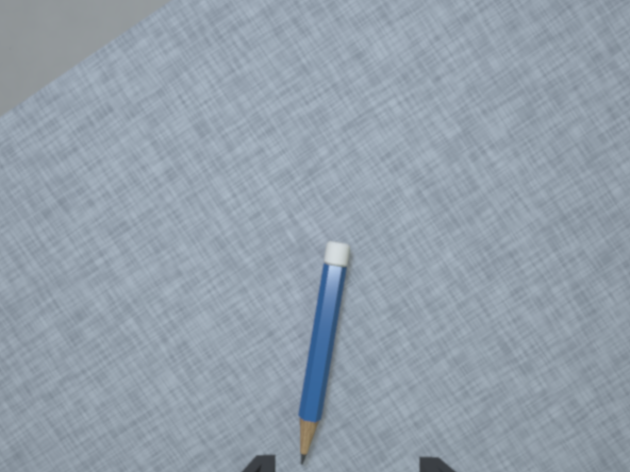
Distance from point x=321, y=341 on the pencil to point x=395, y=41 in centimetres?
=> 12.4
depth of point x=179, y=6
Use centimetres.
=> 22.3
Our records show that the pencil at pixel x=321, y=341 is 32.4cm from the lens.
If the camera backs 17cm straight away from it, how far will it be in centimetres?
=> 49.4
